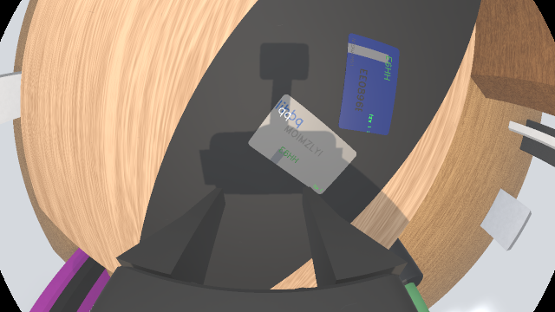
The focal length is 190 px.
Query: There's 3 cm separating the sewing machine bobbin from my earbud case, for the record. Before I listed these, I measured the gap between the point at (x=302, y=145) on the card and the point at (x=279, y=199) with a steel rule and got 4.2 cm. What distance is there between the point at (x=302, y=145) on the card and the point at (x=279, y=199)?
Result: I get 4.2 cm.
